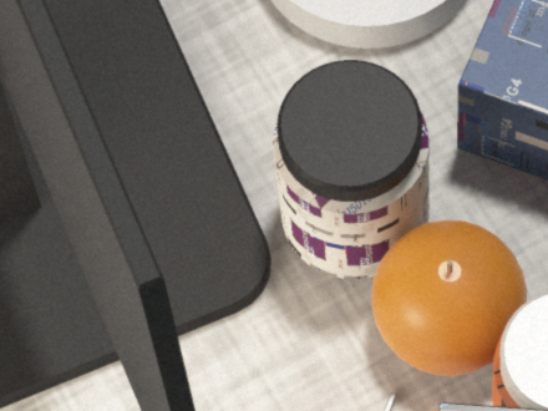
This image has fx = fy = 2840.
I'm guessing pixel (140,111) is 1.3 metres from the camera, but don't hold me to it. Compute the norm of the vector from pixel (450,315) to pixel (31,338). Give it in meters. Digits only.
0.2
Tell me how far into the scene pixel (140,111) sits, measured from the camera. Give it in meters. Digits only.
1.35
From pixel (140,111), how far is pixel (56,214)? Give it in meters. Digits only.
0.06
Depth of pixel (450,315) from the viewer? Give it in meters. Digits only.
1.25
